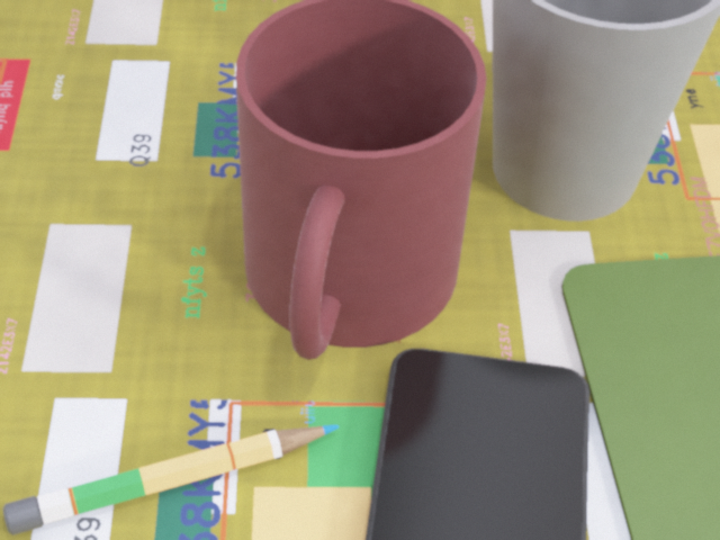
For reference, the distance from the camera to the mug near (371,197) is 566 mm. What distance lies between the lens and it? 566 mm
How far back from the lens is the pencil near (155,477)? Approximately 581 mm
